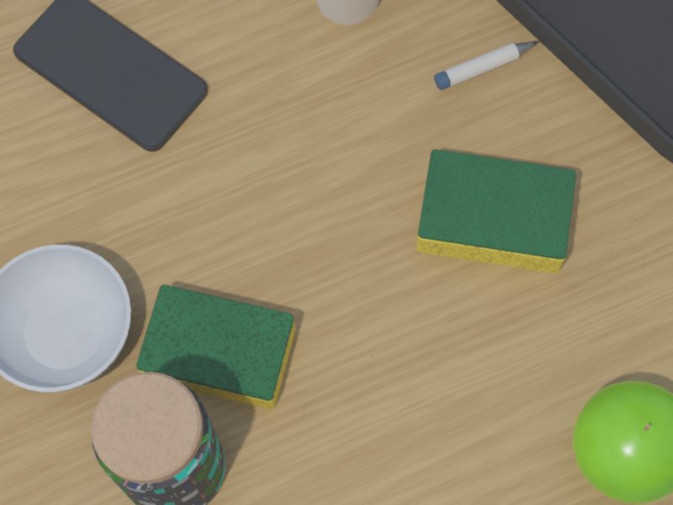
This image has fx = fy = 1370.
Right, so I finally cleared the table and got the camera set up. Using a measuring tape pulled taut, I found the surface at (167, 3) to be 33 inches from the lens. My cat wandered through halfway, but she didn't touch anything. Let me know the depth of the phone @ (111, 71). 32.1 inches
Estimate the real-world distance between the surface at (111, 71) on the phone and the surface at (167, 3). 2.3 inches
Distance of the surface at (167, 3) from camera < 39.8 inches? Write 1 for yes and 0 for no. 1
